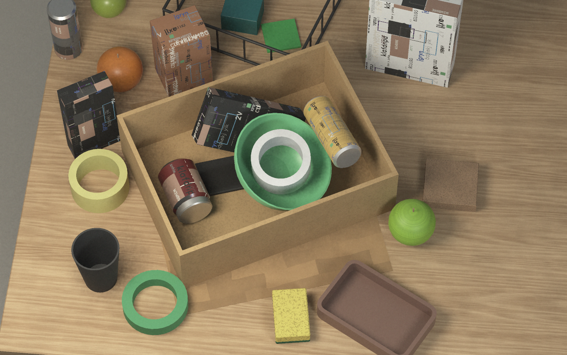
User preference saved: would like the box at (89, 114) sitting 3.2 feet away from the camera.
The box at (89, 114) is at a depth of 10.4 feet.
